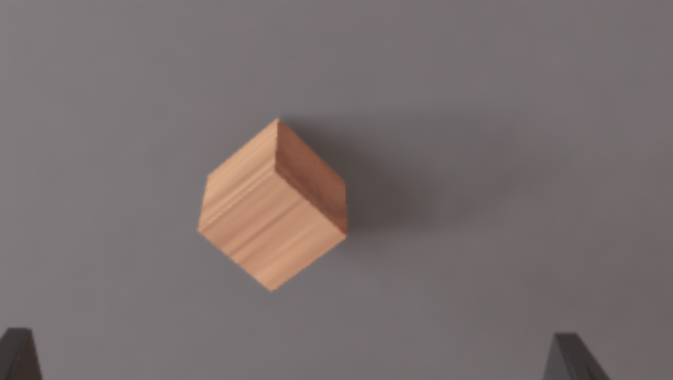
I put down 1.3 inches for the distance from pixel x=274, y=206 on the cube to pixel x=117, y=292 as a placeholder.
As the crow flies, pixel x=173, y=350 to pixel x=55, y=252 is 2 inches.
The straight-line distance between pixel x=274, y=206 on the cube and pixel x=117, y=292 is 3 inches.
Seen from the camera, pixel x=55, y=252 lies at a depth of 9.7 inches.
